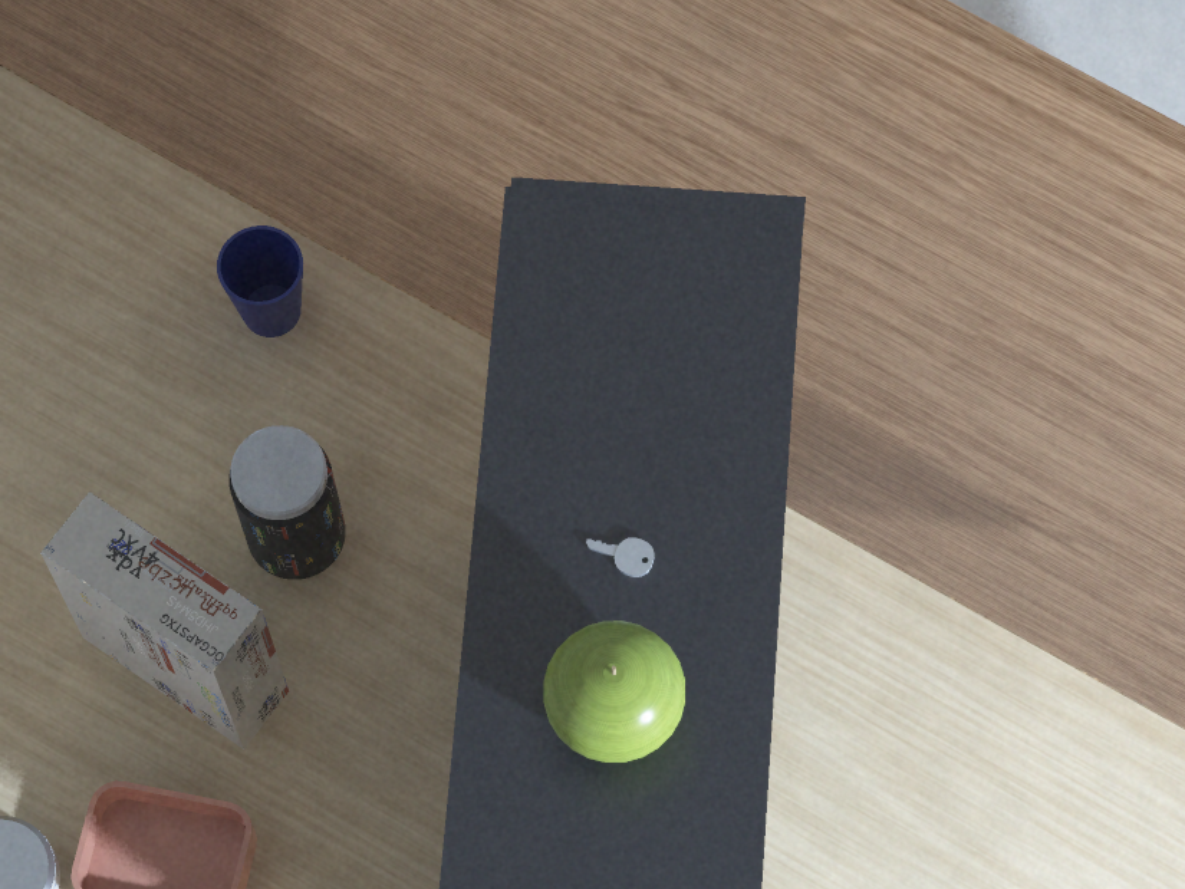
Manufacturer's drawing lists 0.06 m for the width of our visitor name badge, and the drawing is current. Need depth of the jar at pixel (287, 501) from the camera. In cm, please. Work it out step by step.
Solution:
True size: about 7.5 cm
Opposite edges: (238, 517), (335, 486)
Size in the image = sqrt((335 - 238)^2 + (517 - 486)^2) = 102 px
Focal length: about 3580 px
Distance = focal length * true size / size in the image = 3580 * 7.5 / 102 = 263.2 cm
